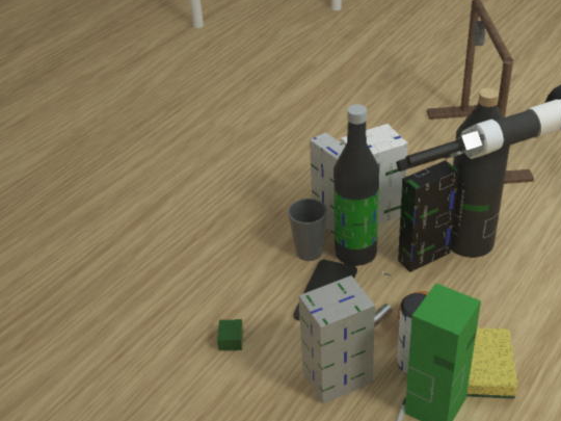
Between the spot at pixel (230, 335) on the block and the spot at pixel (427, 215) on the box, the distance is 380 mm.
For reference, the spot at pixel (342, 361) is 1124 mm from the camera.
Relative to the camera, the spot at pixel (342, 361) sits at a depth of 1124 mm.
